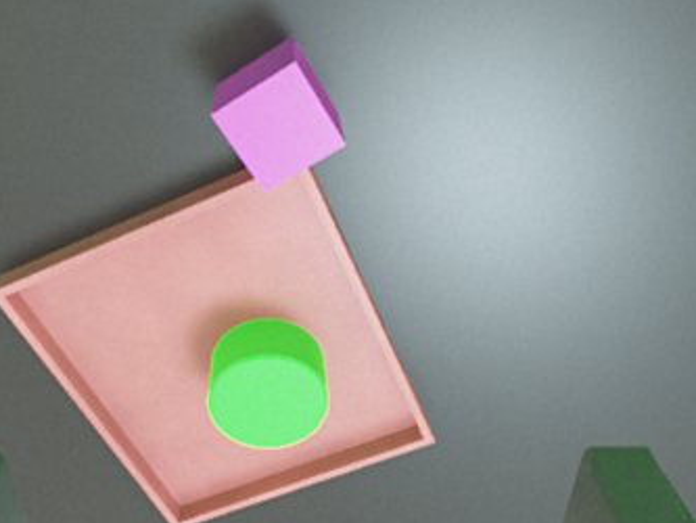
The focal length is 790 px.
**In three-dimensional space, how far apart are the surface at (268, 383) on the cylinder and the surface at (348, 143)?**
10.1 cm

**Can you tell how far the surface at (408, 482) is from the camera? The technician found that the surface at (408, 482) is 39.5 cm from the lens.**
39.5 cm

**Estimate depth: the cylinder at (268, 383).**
31.8 cm

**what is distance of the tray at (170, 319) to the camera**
33.2 cm

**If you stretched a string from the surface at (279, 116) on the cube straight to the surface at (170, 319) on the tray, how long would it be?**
11.3 cm

